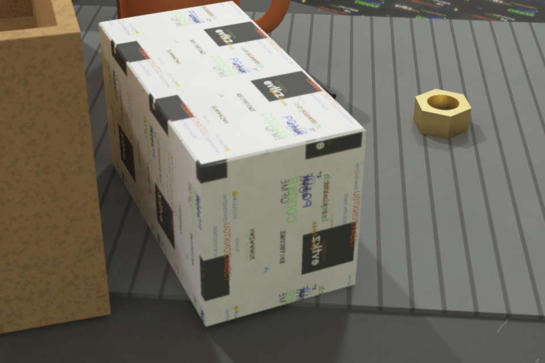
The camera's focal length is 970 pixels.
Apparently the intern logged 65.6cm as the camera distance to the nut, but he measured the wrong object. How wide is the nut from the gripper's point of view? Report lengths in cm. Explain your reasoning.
Distance ≈ 49.7 cm
Edge pixels: (414, 108), (470, 119)
Apparent size = sqrt((470 - 414)^2 + (119 - 108)^2) = 57 px
Real size = distance * apparent size / focal length = 49.7 * 57 / 970 = 2.9 cm
